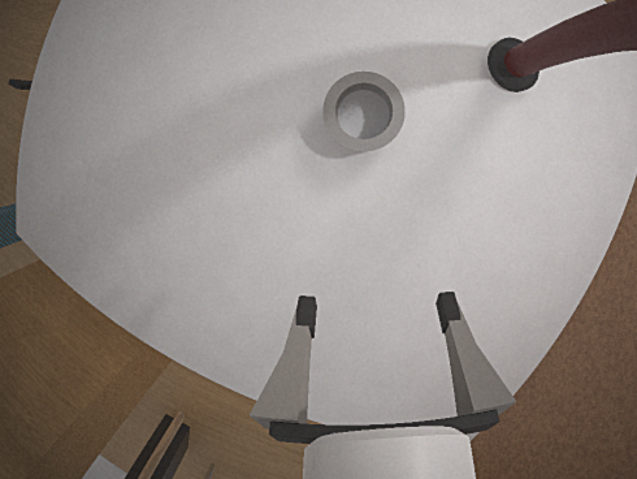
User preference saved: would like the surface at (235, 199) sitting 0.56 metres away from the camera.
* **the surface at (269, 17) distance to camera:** 0.377 metres
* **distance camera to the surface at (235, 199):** 0.469 metres
